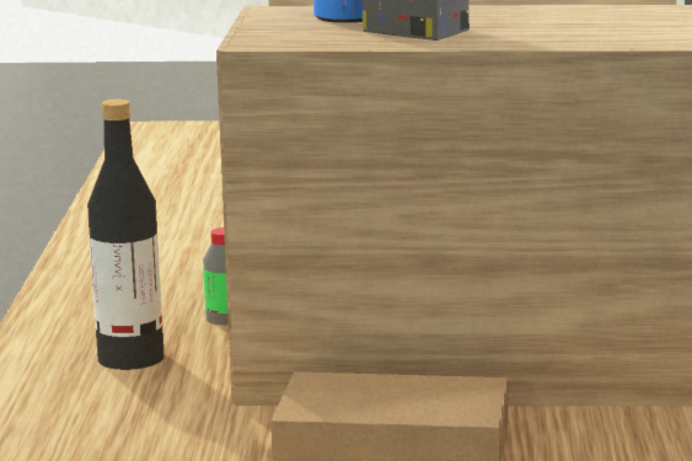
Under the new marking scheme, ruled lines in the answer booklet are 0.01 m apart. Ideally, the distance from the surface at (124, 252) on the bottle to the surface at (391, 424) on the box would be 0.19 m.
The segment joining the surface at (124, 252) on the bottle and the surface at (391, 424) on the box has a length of 0.43 m.
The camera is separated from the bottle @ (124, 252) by 2.24 m.
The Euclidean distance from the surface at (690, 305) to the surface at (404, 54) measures 0.4 m.
